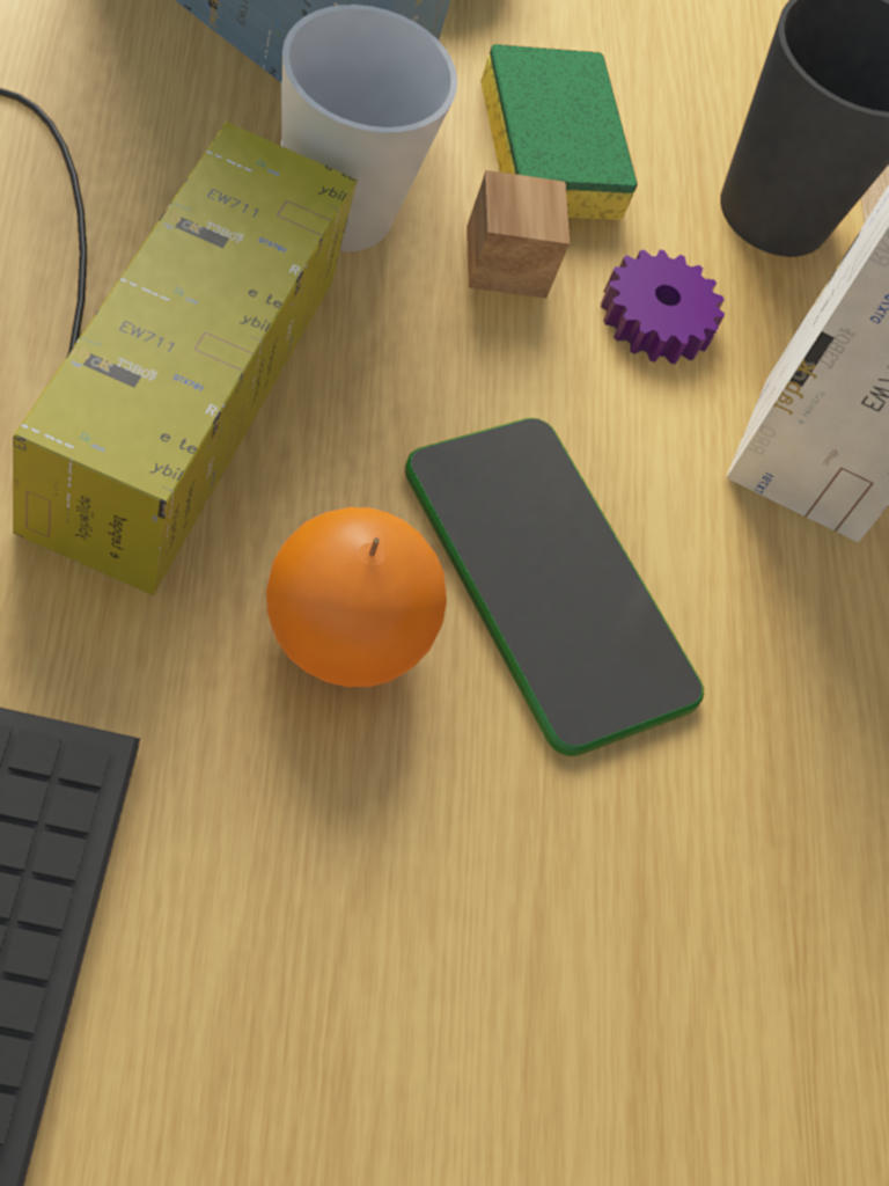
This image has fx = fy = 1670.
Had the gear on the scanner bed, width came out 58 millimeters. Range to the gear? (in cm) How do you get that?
True span ~ 5.8 cm (from the question)
Edge pixels: (609, 280), (714, 333)
Apparent span = sqrt((714 - 609)**2 + (333 - 280)**2) = 118 px
Depth = focal length * true span / apparent span = 1670 * 5.8 / 118 = 82.1 cm
